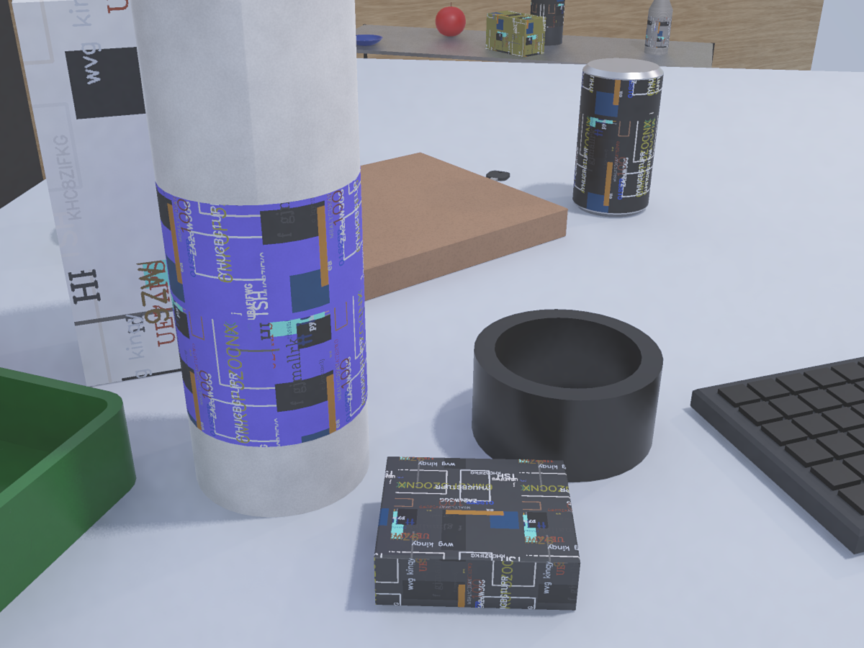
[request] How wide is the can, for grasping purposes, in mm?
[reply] The true width of the can is 65 millimetres.
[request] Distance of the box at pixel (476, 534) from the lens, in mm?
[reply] The box at pixel (476, 534) has a depth from the camera of 383 millimetres.
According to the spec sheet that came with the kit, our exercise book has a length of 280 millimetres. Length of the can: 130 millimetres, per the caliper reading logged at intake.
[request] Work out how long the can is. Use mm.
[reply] The overall length of the can works out to 130 millimetres.
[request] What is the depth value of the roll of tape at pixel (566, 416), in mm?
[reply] The camera is separated from the roll of tape at pixel (566, 416) by 441 millimetres.
